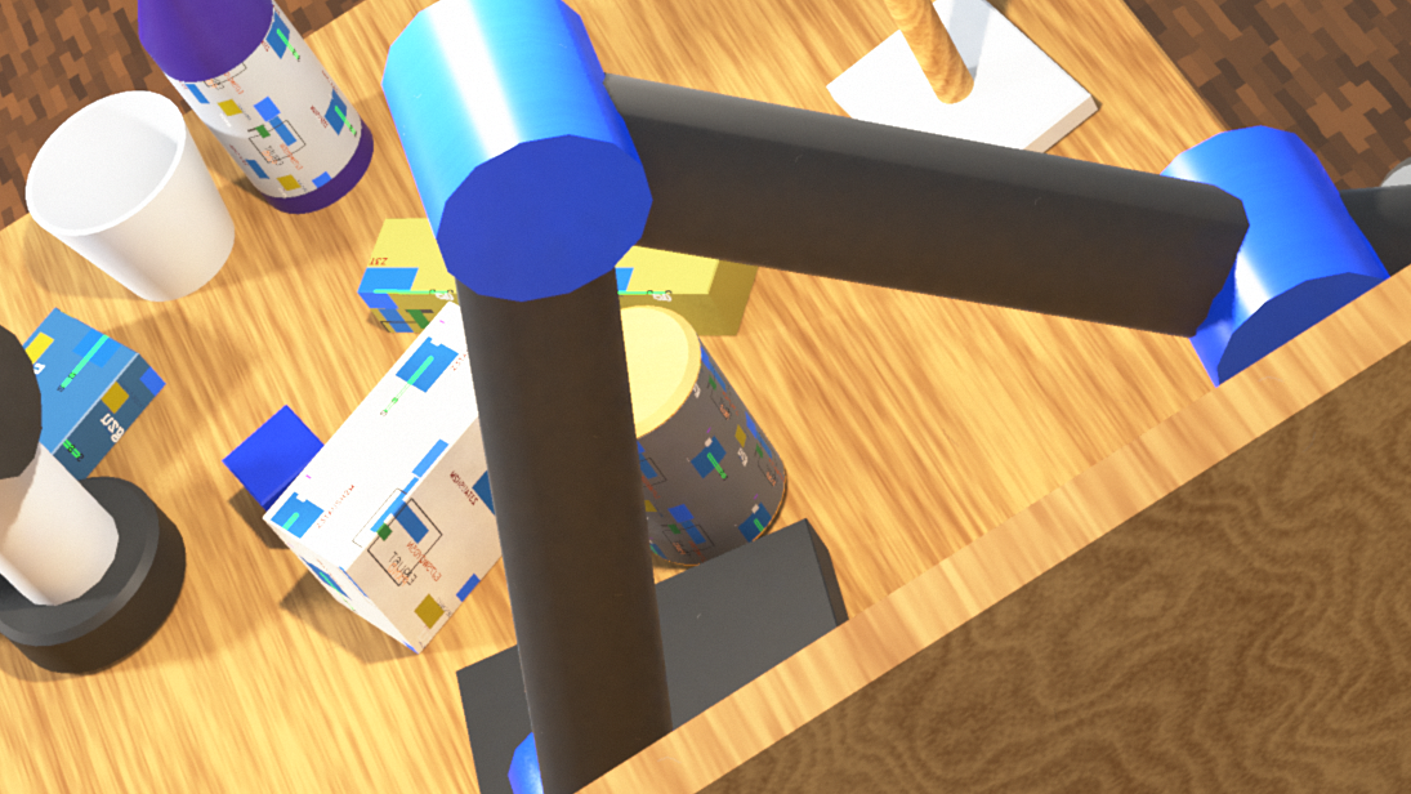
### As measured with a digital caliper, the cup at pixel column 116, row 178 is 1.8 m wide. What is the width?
It looks closer to 0.08 m, so I'd double-check that 1.8 m.

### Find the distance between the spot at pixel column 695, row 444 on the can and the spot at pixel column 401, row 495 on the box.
about 0.15 m

